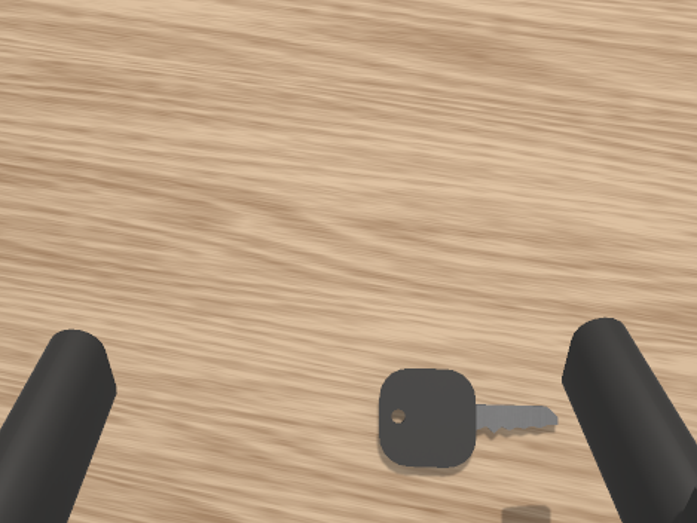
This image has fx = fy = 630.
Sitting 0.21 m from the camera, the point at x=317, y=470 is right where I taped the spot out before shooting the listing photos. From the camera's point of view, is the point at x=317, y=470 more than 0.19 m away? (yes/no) yes
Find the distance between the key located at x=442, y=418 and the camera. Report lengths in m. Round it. approx. 0.21 m
